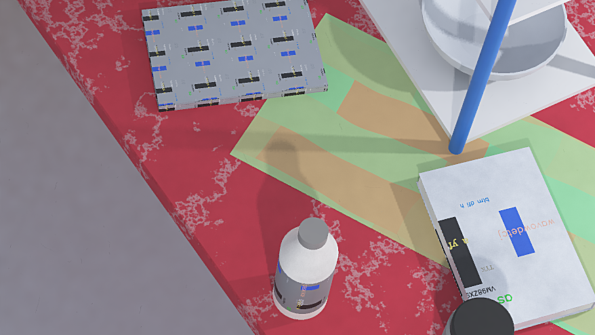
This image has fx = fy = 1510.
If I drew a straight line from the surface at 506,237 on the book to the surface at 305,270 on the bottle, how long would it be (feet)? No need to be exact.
1 ft
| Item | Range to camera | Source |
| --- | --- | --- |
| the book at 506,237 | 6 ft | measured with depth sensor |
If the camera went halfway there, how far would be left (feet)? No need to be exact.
3 ft
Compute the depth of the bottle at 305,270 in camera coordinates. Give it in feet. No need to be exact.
5 ft
